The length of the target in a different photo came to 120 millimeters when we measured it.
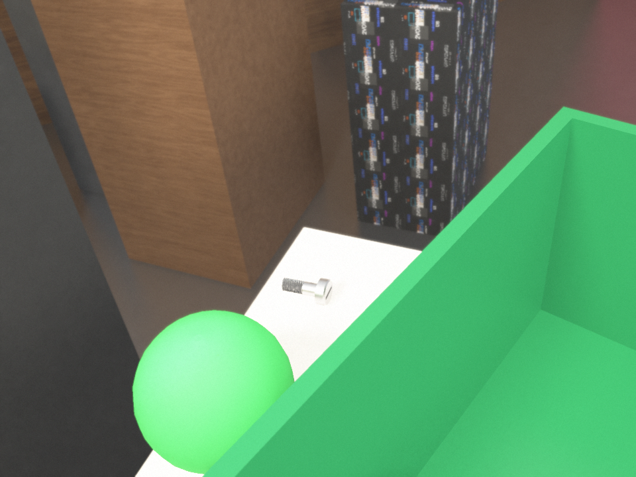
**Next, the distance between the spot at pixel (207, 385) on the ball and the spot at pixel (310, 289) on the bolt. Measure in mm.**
123

